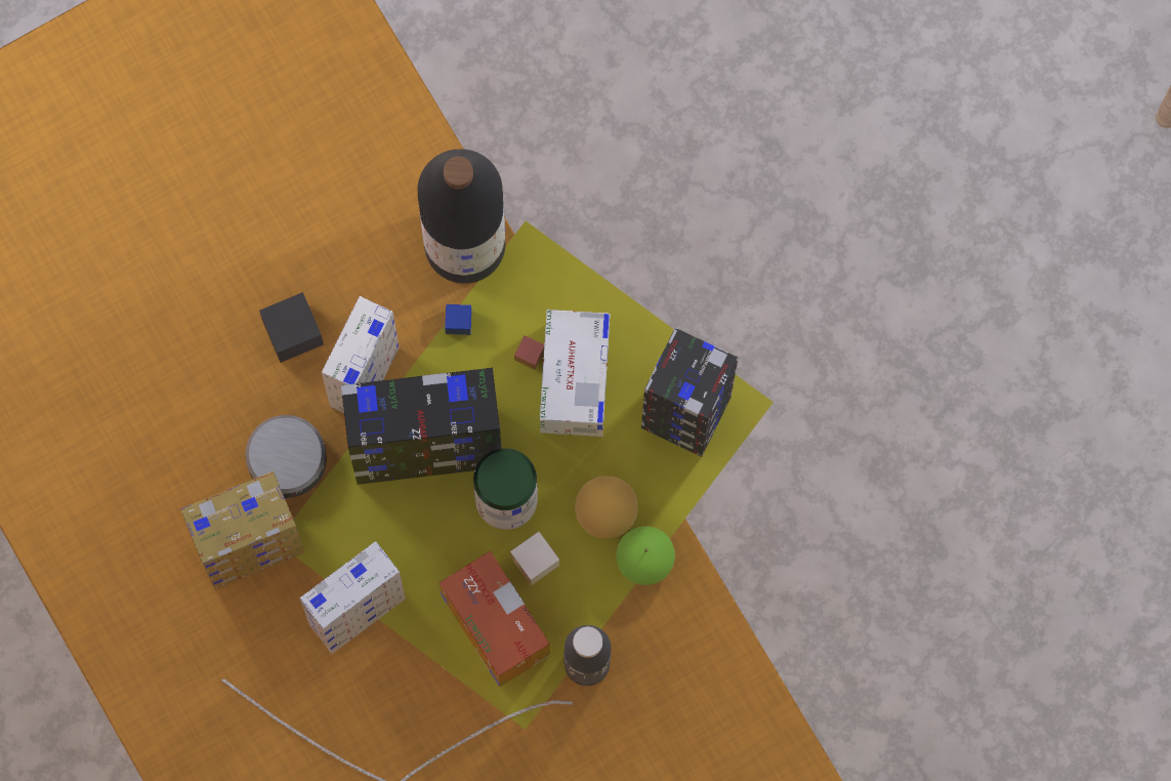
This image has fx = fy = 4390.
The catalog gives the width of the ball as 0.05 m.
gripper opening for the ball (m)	0.05
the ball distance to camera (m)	3.56
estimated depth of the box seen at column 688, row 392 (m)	3.48
